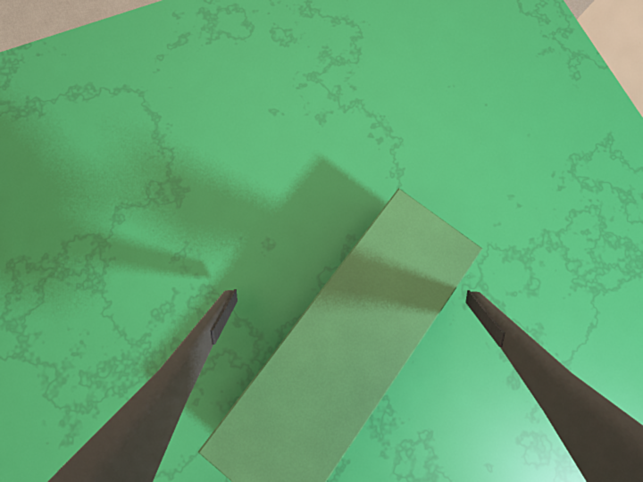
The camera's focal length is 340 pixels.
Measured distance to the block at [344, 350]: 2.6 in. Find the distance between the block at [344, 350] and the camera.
The stated value is 2.6 in.
